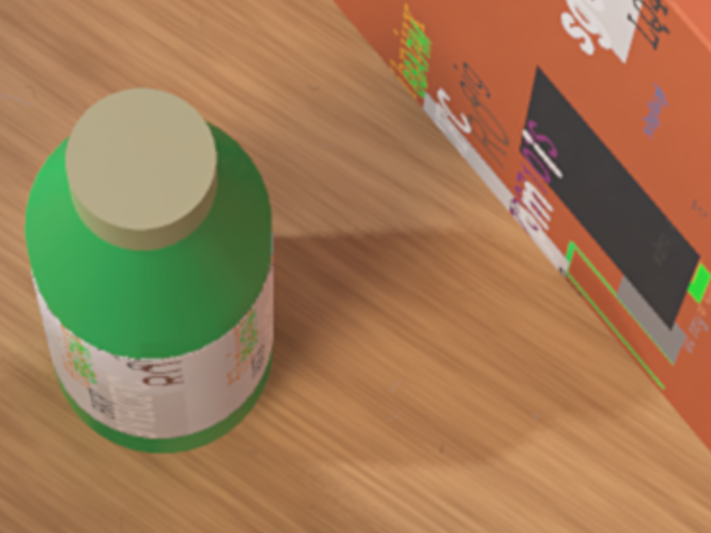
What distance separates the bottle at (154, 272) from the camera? 64.7 cm
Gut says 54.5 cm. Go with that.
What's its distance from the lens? 64.7 cm
